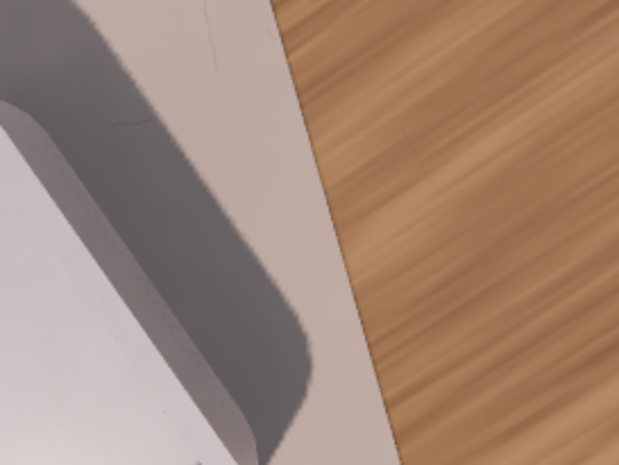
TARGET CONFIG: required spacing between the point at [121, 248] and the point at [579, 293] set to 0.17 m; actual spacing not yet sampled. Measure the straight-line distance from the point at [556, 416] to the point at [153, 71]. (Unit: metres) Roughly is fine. 0.15
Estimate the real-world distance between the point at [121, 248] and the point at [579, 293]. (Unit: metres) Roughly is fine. 0.13
